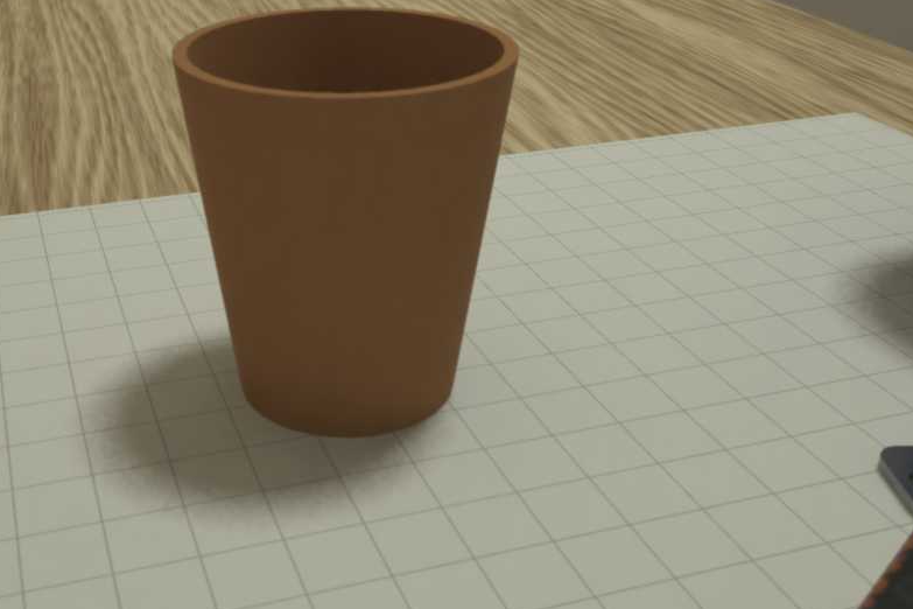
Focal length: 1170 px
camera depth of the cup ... 22.5 centimetres
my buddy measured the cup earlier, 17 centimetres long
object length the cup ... 17 centimetres
